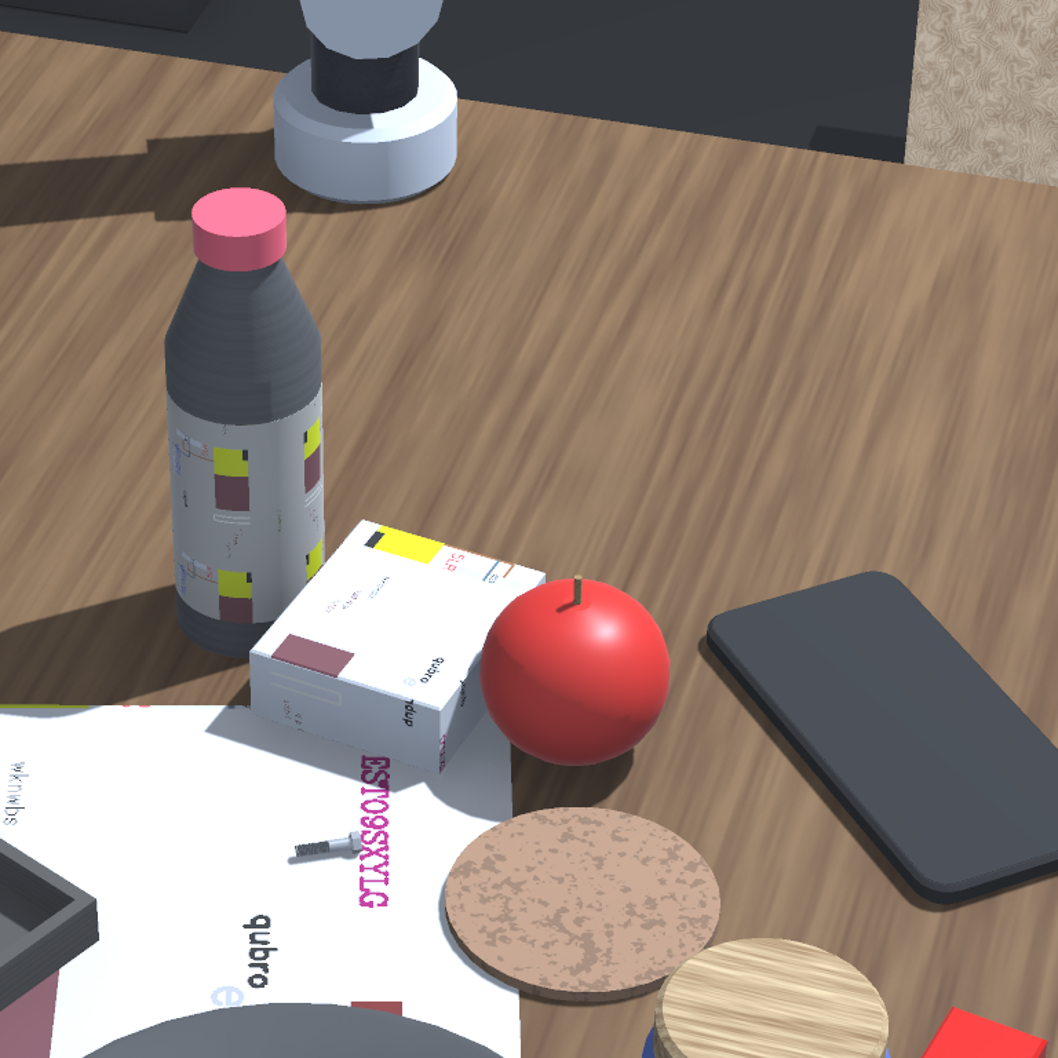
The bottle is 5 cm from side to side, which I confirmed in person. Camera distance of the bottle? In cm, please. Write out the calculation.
Physical size ≈ 5.0 cm (from the question)
Edge pixels: (168, 425), (321, 420)
Size in the image = √((321 - 168)² + (425 - 420)²) = 153 px
Focal length ≈ 3650 px
Distance = focal length × physical size / size in the image = 3650 × 5.0 / 153 = 119.3 cm
